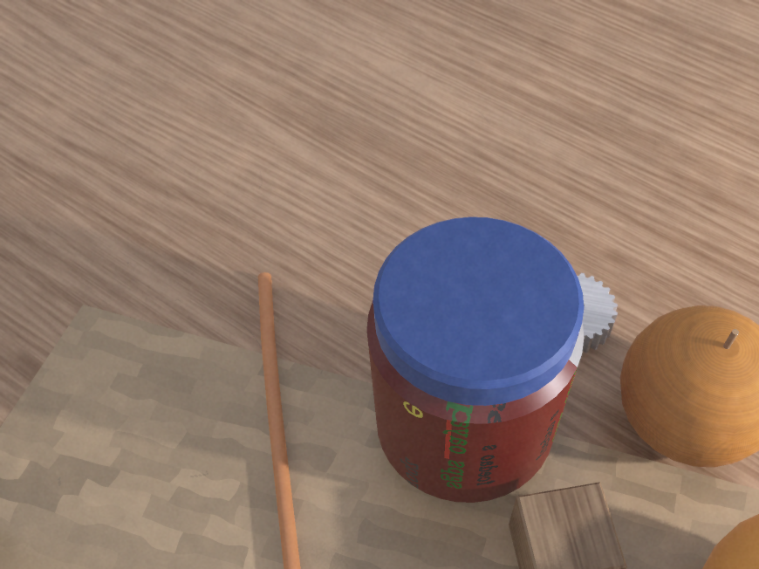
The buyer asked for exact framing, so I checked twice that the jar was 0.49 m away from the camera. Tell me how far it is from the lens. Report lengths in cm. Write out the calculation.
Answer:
Depth ≈ 49.0 cm (as stated)
No estimate is needed, so the answer is 49.0 cm.
